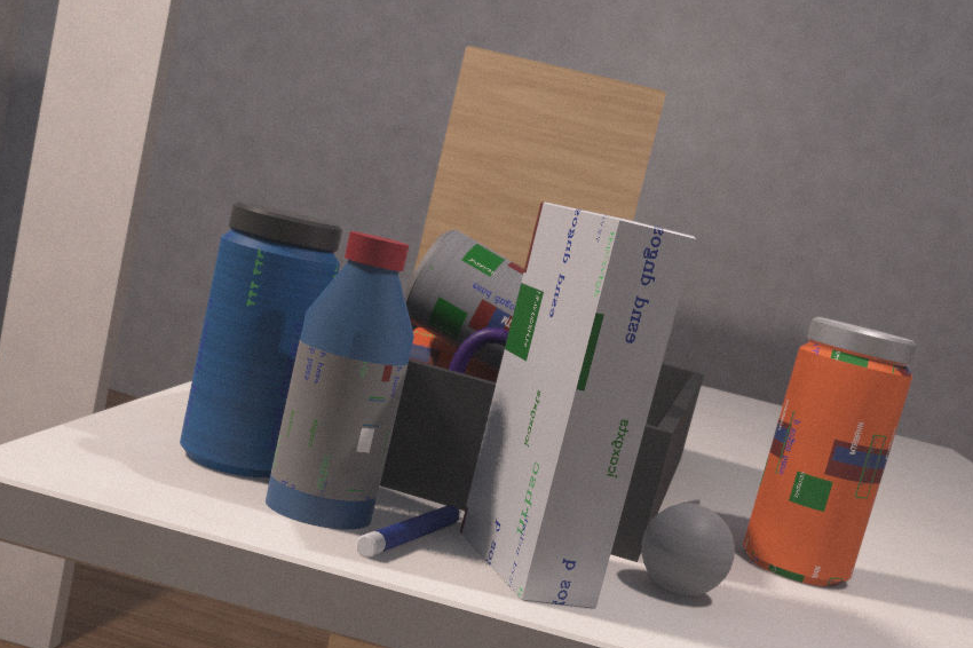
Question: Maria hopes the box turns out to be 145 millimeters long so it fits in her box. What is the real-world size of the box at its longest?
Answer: Probably 178 millimeters.

